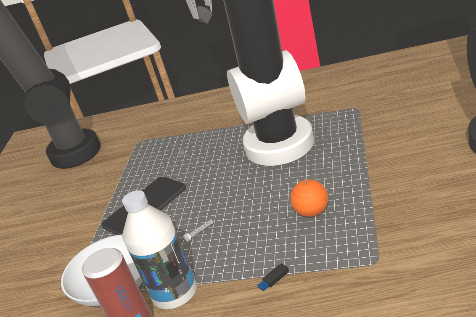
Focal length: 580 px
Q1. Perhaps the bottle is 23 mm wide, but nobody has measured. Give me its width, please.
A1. I'd say 67 mm.

